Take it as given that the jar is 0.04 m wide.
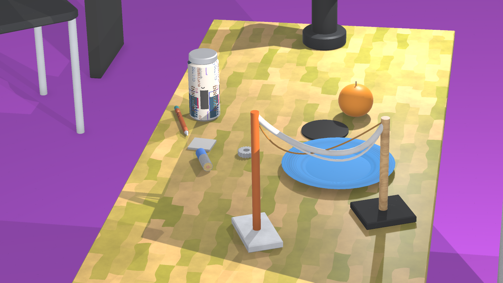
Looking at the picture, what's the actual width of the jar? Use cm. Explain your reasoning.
True size = 4.0 cm, as given
So the width is 4.0 cm.
